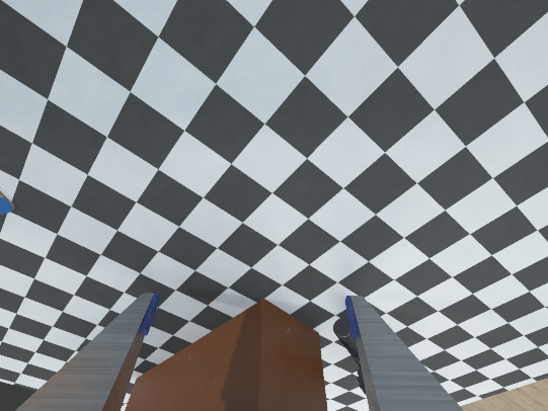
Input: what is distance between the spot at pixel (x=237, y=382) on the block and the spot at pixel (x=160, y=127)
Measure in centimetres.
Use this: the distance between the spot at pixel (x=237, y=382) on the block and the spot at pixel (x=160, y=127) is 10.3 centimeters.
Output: 10.3 centimeters.
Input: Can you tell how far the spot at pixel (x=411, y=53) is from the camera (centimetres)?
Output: 8.2 centimeters.
